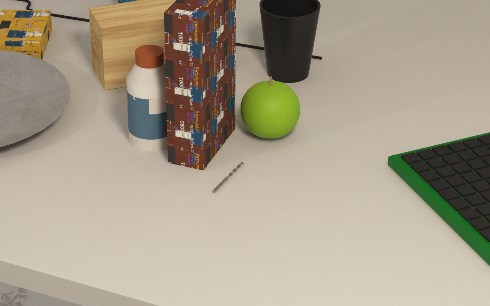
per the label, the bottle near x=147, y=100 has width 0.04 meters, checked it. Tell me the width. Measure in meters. The physical width of the bottle near x=147, y=100 comes out to 0.04 meters.
